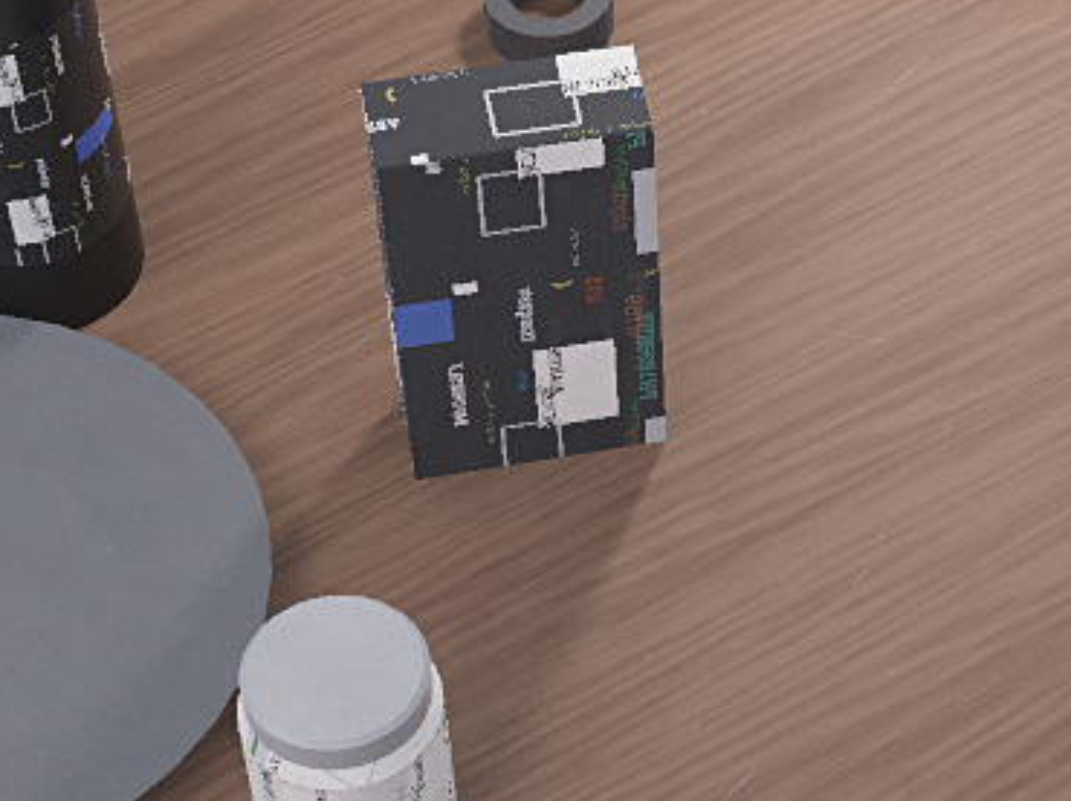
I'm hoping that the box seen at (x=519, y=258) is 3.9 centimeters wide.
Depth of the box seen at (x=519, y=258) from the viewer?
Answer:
130.6 centimeters
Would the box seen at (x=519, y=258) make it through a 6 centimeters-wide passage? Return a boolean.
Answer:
false
